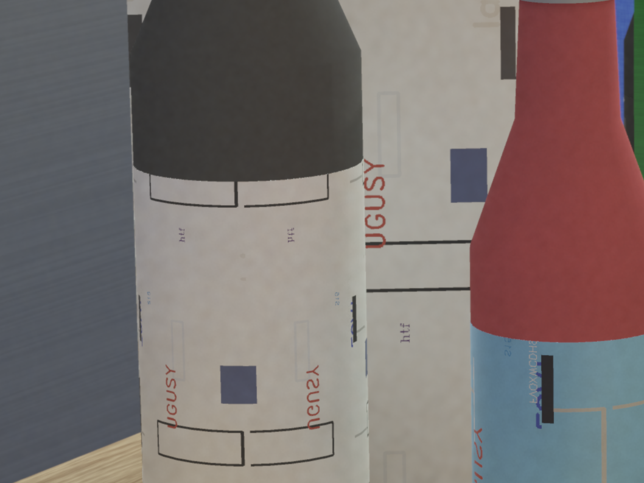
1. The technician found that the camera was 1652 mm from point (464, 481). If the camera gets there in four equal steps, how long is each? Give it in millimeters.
That would be 413 mm.
